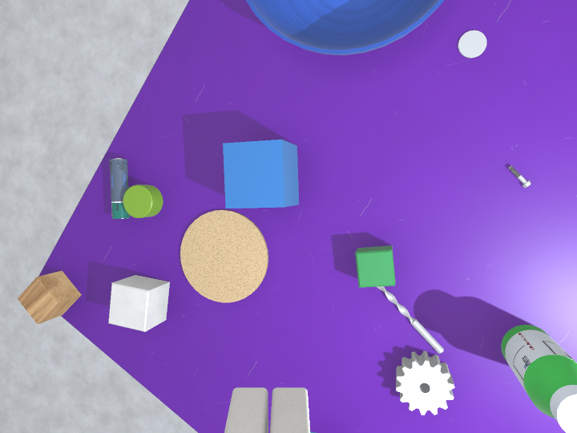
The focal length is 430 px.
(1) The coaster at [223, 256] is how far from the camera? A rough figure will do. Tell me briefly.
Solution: Roughly 45cm.
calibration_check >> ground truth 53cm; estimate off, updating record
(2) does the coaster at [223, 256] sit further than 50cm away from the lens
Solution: Yes.
